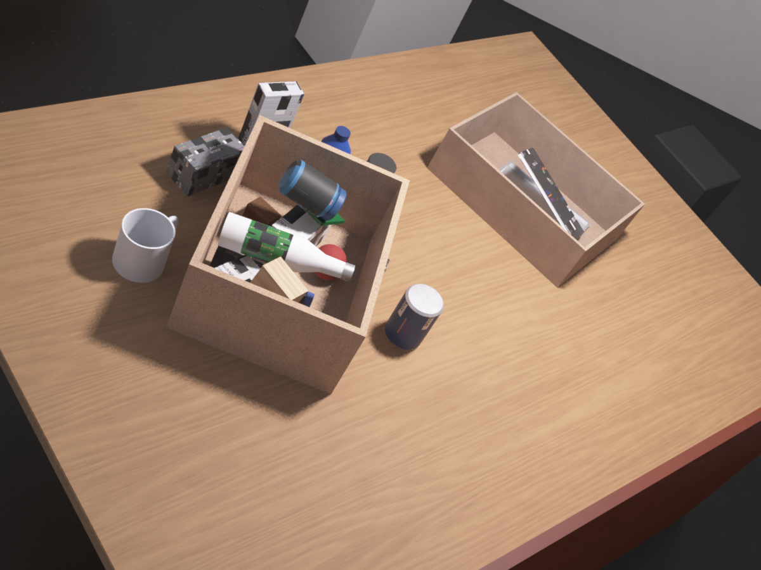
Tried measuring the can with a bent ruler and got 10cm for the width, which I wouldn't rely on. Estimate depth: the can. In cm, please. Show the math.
Real size ≈ 7.2 cm
Endpoints: (397, 305), (430, 328)
Size in the image = sqrt((430 - 397)^2 + (328 - 305)^2) = 40 px
Focal length ≈ 1060 px
Depth = focal length * real size / size in the image = 1060 * 7.2 / 40 = 190.8 cm
